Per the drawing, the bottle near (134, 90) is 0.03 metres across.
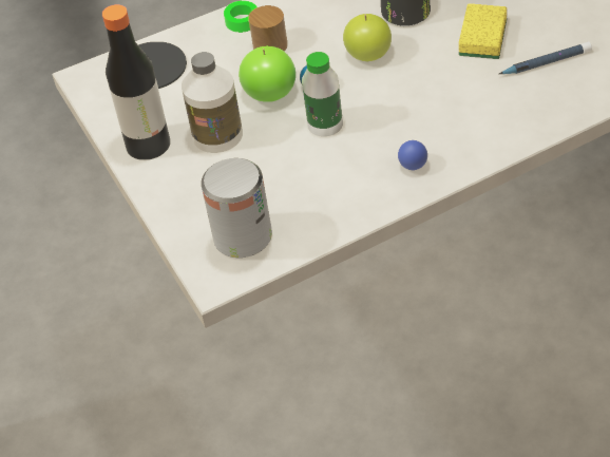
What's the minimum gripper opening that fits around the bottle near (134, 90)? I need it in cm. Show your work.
Actual size ≈ 3.0 cm (from the question)
So the width is 3.0 cm.
